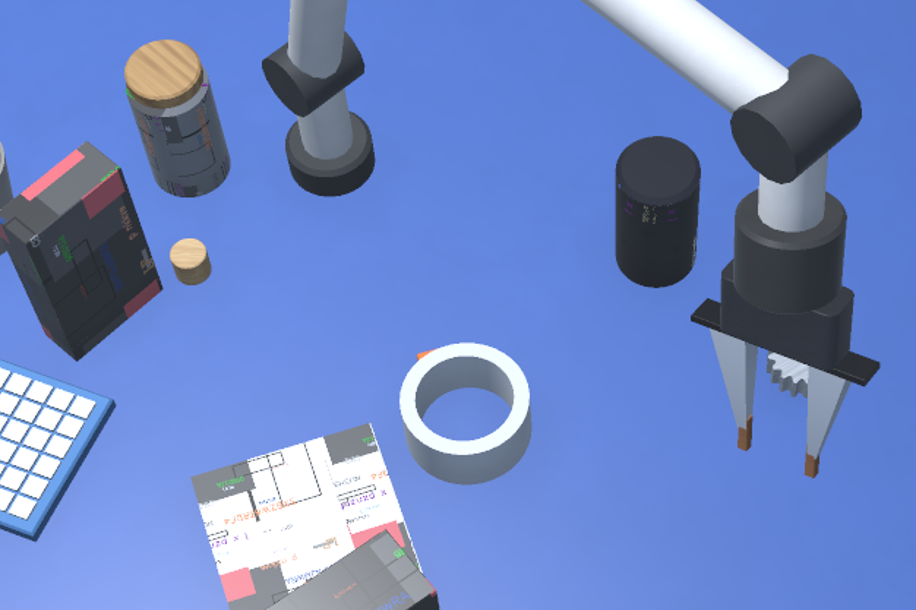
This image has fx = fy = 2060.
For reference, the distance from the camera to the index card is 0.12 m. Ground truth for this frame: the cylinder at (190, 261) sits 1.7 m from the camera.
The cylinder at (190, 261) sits 1.7 m from the camera.
